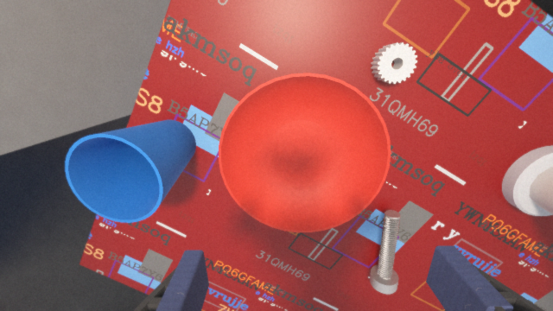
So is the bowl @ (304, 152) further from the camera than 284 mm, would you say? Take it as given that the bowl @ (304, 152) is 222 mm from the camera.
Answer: no
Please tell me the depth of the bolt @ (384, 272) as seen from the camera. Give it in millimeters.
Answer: 245
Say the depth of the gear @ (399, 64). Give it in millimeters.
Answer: 184
